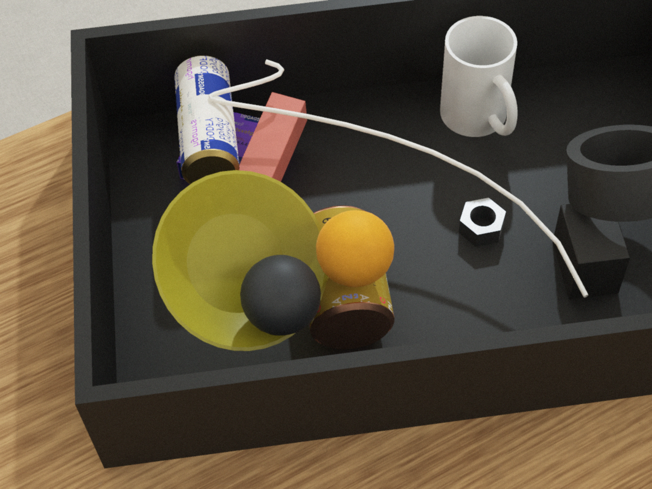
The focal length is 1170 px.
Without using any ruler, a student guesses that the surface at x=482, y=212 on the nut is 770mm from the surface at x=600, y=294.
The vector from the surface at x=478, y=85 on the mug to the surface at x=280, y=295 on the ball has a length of 320mm.
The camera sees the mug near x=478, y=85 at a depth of 1116mm.
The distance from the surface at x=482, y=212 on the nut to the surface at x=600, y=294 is 135mm.
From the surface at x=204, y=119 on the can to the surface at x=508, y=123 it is 289mm.
